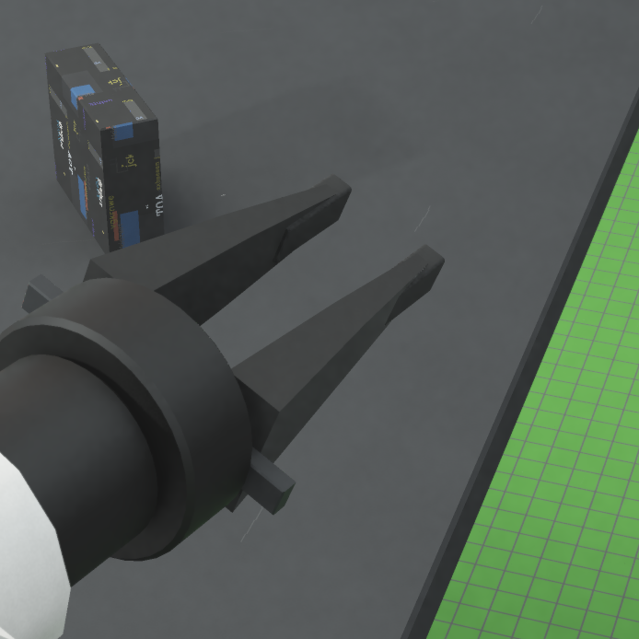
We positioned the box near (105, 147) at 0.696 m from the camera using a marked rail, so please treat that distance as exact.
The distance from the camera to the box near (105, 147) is 0.696 m.
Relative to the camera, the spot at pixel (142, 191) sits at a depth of 0.713 m.
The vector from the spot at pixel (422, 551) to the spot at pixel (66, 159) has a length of 0.245 m.
